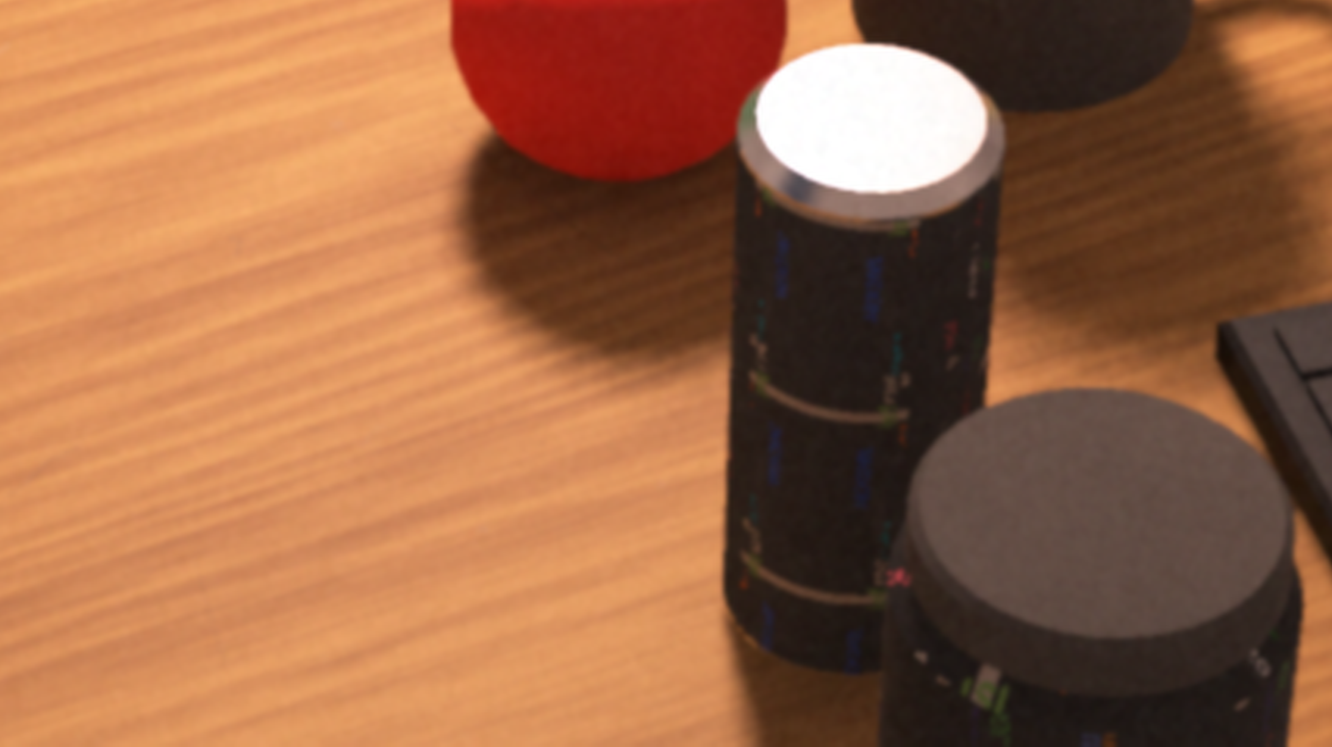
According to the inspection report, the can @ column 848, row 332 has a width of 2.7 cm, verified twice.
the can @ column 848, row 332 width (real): 2.7 cm
